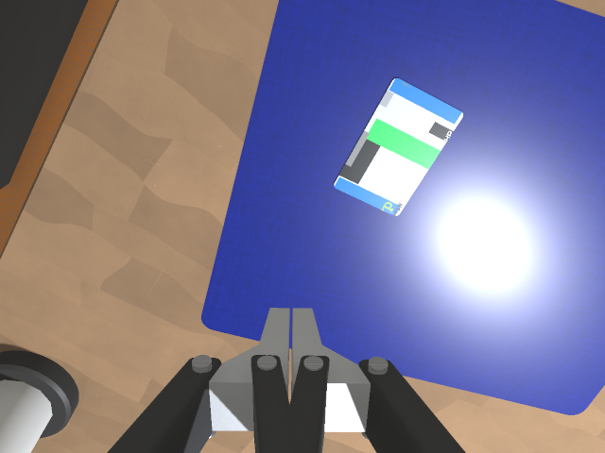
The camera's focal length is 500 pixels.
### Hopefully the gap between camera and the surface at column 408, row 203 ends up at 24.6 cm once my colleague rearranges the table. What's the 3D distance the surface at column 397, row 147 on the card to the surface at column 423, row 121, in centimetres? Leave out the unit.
2.4

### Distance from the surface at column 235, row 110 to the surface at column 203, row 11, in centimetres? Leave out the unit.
6.3

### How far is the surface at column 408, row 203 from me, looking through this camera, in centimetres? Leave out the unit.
36

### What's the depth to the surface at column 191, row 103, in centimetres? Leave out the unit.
33

